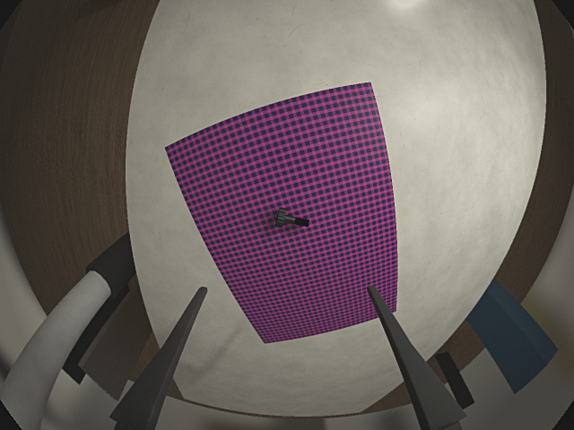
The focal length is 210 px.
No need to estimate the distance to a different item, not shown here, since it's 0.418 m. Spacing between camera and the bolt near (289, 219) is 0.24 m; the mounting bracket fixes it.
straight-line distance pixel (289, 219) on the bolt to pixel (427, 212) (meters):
0.197
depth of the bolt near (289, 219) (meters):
0.24
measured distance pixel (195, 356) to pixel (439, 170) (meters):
0.595
